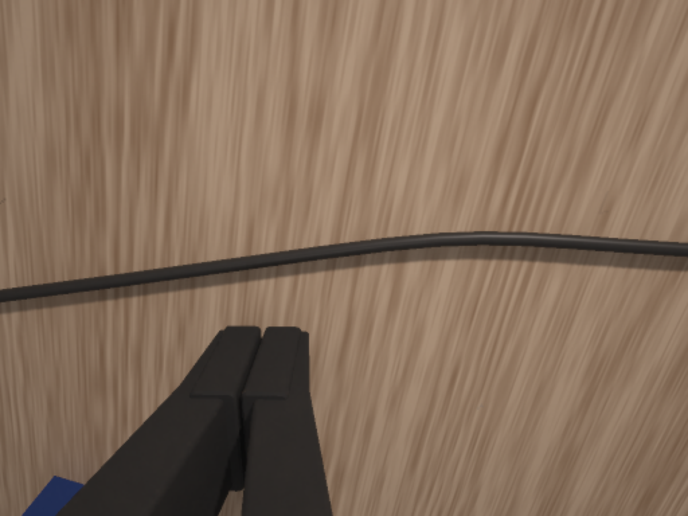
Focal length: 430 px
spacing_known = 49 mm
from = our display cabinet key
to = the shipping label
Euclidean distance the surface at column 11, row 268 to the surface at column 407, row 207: 101 mm
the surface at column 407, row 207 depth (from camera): 101 mm
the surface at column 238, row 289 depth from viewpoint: 108 mm
